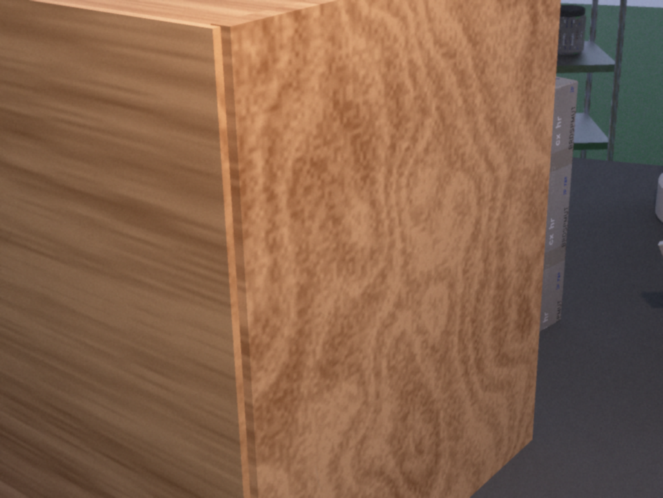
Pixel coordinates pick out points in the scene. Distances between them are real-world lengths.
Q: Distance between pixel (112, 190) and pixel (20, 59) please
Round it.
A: 0.06 m.
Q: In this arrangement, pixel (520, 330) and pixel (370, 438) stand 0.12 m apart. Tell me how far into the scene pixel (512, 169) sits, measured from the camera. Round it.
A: 0.46 m.
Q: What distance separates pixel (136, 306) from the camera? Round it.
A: 0.37 m.
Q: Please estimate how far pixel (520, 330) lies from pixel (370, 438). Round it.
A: 0.12 m.
